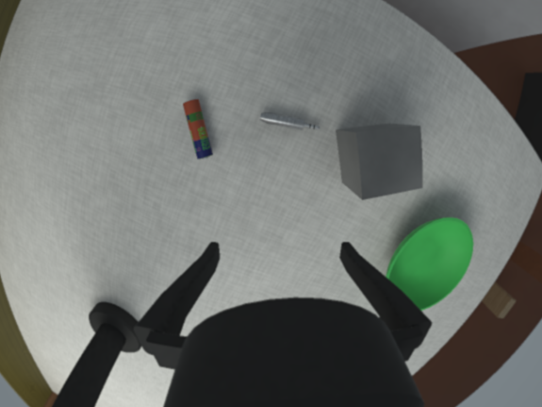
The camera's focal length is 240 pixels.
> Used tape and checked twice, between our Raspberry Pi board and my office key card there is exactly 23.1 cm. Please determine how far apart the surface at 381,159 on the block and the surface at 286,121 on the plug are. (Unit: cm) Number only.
8.1
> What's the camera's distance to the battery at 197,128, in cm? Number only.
18.8
